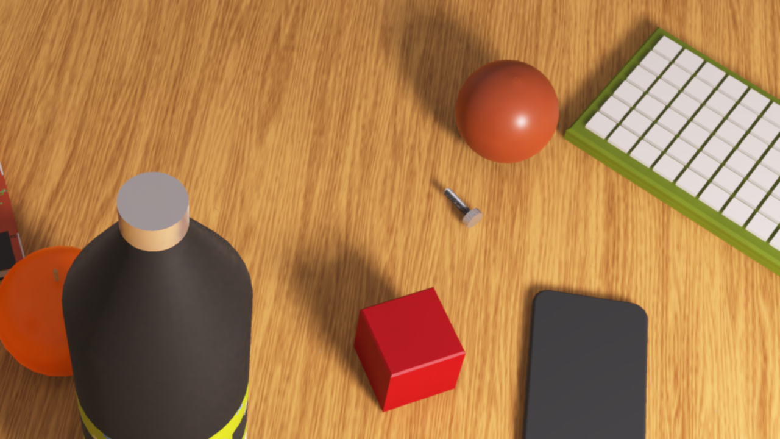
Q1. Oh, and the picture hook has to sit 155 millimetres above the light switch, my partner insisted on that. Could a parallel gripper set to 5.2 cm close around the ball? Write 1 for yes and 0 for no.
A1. 0

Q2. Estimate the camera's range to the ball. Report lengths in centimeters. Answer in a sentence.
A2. The z-distance from the camera to the ball is 97.3 cm.

